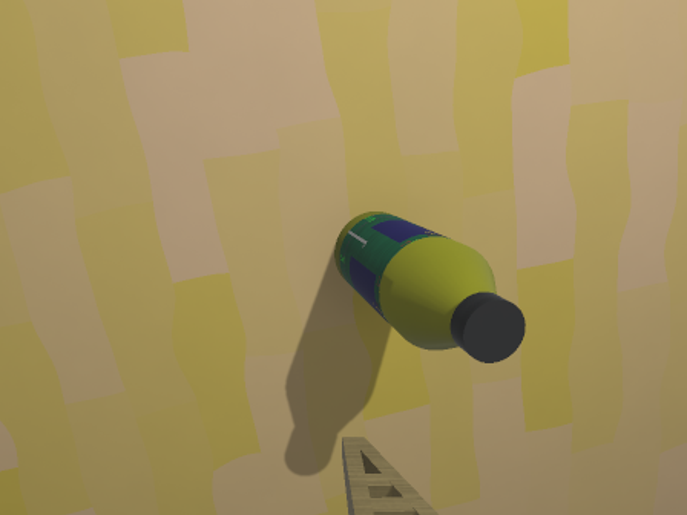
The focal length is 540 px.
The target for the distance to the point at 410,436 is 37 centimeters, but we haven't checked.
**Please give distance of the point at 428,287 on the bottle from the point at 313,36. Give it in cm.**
19.6 centimeters

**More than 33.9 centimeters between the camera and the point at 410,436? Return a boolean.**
true

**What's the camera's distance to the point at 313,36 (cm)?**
36.3 centimeters

